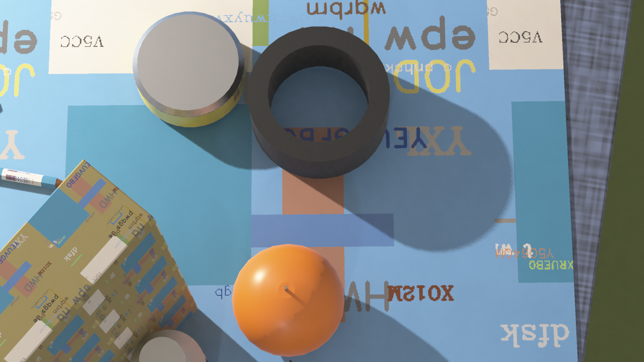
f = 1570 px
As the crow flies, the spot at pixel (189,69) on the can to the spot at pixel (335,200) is 148 mm.
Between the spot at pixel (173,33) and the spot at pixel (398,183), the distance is 206 mm.
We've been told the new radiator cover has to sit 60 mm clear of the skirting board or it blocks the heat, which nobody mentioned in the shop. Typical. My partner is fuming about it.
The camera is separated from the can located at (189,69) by 1185 mm.
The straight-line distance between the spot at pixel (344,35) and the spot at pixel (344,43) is 6 mm.
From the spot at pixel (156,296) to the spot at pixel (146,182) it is 183 mm.
